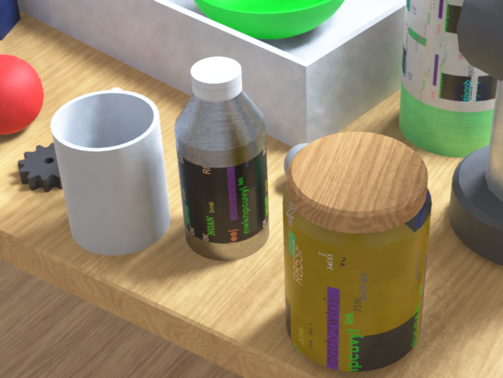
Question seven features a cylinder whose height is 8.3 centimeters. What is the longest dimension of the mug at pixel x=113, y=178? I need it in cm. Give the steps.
Distance from the camera ≈ 67.2 cm
Endpoints: (99, 91), (130, 253)
Size in the image = √((130 − 99)² + (253 − 91)²) = 165 px
Focal length ≈ 1020 px
Real size = distance from the camera × size in the image ÷ focal length = 67.2 × 165 ÷ 1020 = 10.9 cm
